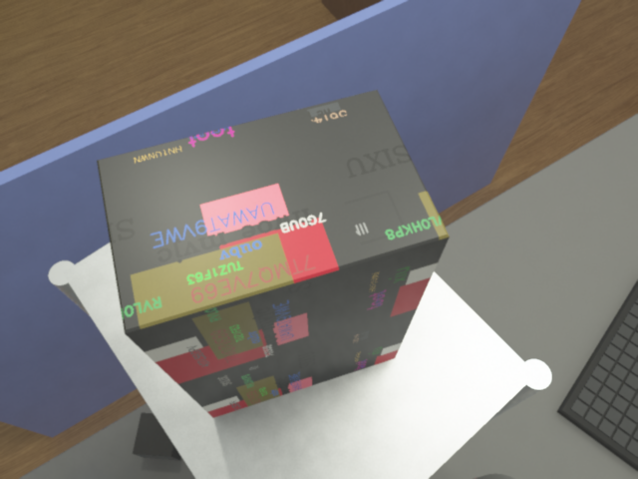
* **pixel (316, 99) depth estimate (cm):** 91
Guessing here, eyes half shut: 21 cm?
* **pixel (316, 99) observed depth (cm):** 91
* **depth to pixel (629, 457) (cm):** 67.2
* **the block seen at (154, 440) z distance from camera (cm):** 65.3
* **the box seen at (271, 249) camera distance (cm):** 17.3
